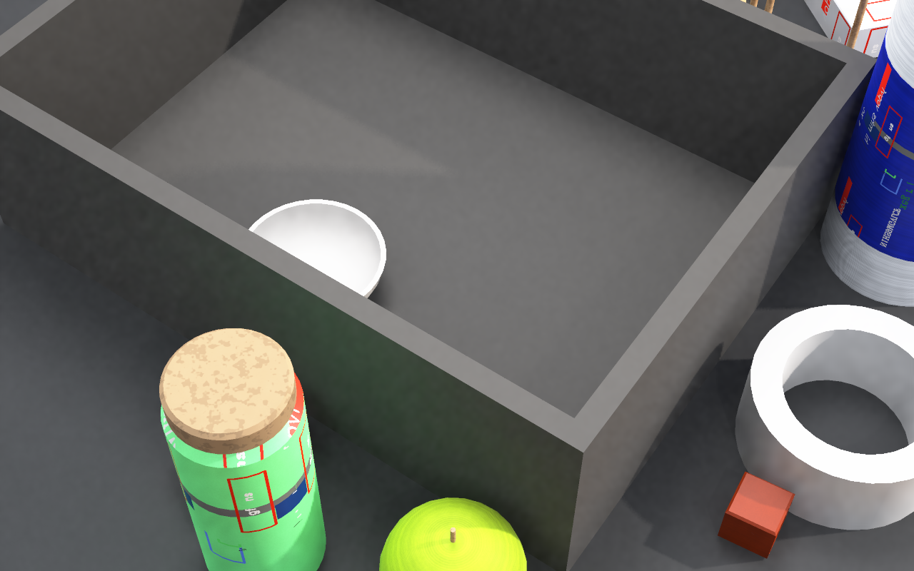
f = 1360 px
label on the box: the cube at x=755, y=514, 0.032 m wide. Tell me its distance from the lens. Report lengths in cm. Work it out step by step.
True size = 3.2 cm, as given
Edges: (730, 503), (781, 526)
Apparent size = √((781 − 730)² + (526 − 503)²) = 56 px
Distance from the camera = focal length × true size ÷ apparent size = 1360 × 3.2 ÷ 56 = 77.7 cm
